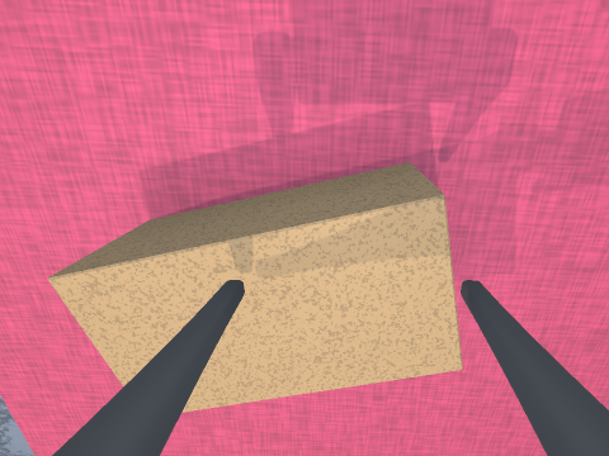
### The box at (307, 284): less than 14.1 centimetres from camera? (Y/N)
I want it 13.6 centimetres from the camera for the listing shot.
Y.

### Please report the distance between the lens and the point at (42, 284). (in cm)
22.9 centimetres.

